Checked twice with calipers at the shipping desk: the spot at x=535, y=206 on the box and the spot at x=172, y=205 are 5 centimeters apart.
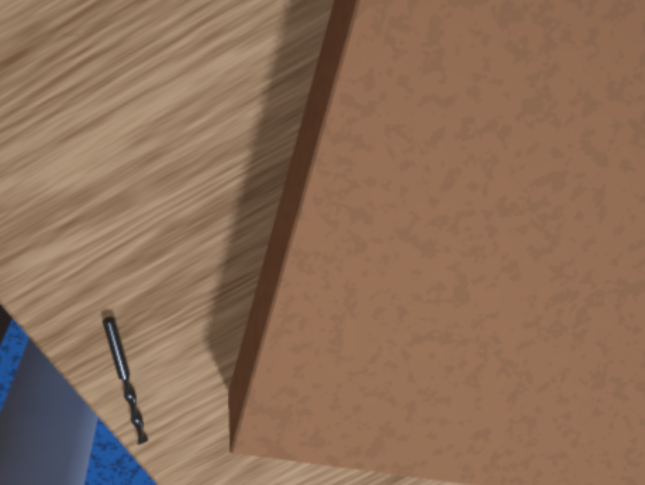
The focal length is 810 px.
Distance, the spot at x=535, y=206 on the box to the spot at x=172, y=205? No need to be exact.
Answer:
5 centimeters
